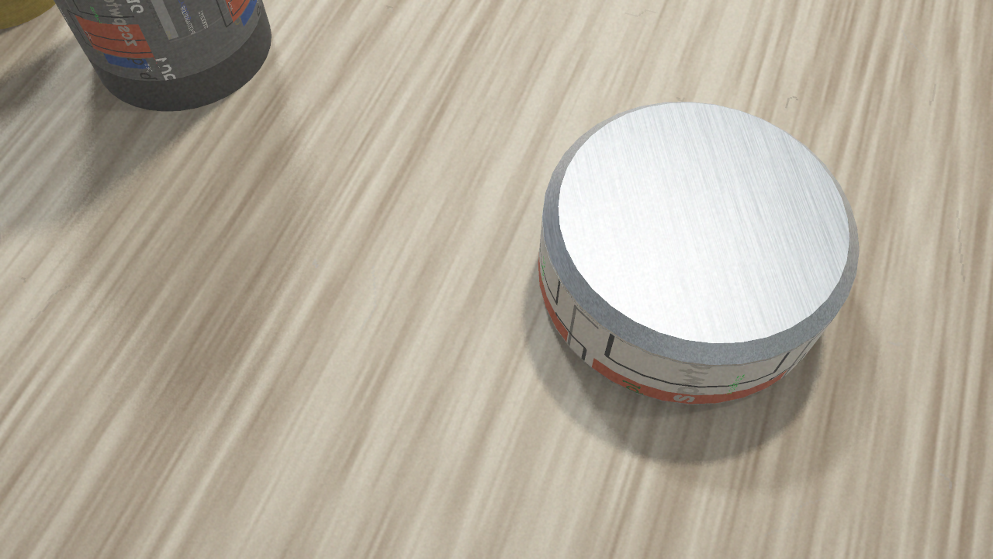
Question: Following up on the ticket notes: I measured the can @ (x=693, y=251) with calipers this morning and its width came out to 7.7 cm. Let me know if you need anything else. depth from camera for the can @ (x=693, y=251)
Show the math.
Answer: Actual span = 7.7 cm (given)
Endpoints: (541, 234), (856, 273)
Span in the image = sqrt((856 - 541)^2 + (273 - 234)^2) = 317 px
Focal length ≈ 830 px
Depth = focal length * actual span / span in the image = 830 * 7.7 / 317 = 20.2 cm
